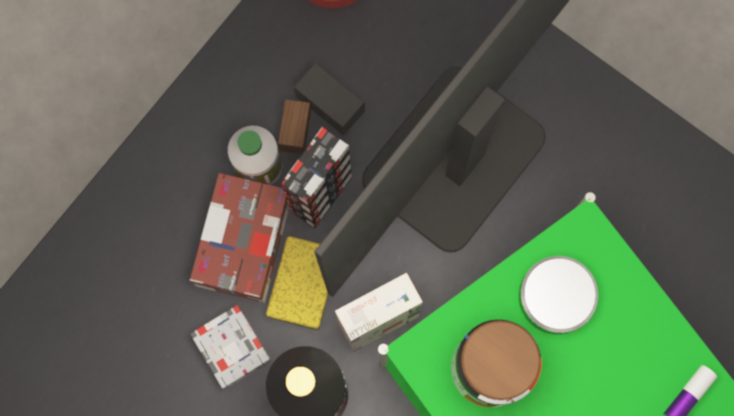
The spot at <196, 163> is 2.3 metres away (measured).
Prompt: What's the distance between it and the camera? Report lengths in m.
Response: 2.3 metres

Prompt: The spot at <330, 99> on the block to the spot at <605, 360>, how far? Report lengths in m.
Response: 0.7 metres

